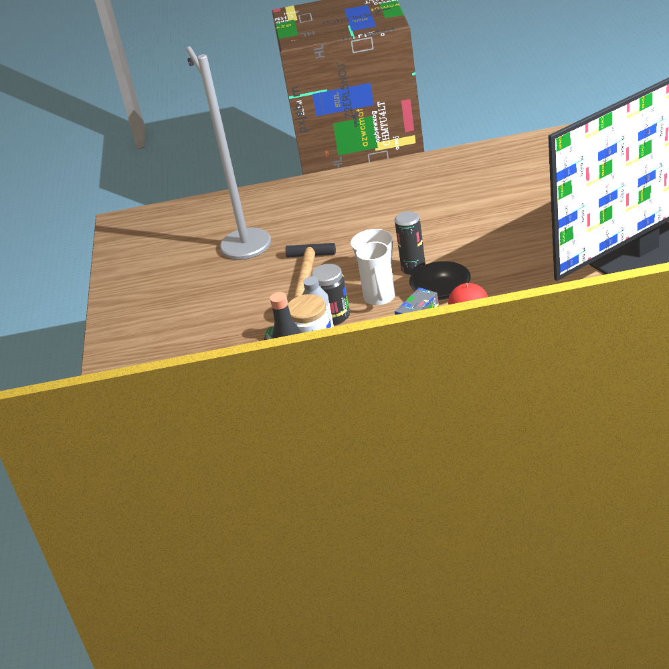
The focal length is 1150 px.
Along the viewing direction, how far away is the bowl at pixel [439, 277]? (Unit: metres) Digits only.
2.44
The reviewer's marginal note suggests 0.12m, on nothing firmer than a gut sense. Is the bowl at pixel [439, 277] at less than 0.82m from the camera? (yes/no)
no
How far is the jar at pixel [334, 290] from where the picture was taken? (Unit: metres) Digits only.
2.32
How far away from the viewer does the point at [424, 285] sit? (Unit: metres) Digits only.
2.43
